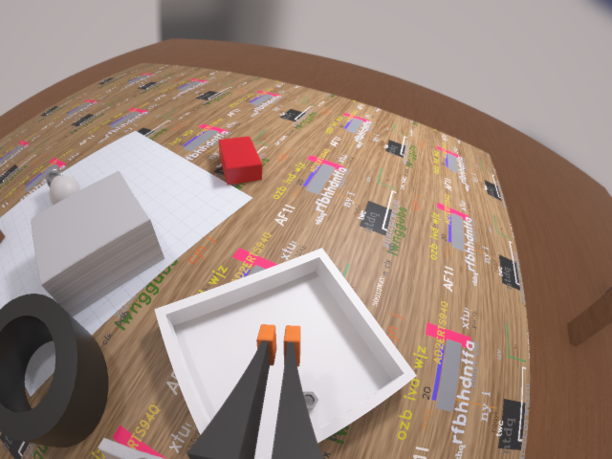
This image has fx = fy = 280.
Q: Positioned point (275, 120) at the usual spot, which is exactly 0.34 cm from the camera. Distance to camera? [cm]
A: That 0.34 cm doesn't fit this picture. I'd estimate 46.9 cm.
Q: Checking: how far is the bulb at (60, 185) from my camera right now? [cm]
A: ~23.9 cm
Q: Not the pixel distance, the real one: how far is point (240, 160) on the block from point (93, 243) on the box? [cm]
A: ~19.6 cm
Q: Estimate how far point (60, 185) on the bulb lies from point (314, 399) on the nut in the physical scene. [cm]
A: ~34.1 cm
